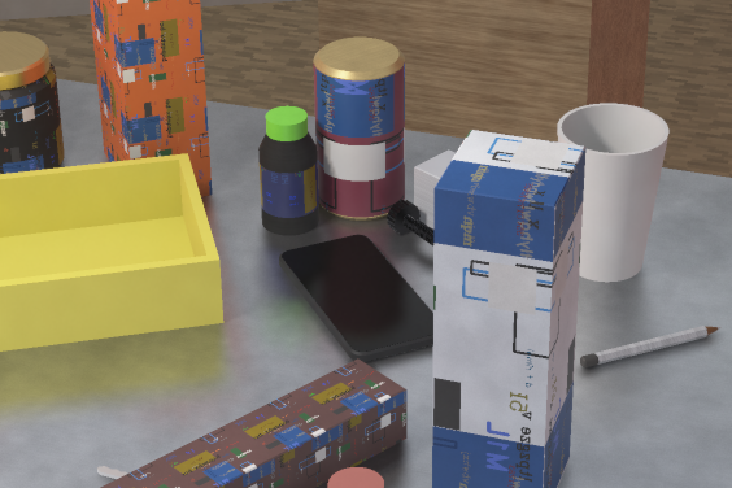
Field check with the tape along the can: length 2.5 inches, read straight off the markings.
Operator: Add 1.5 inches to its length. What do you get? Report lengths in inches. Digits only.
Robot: 4
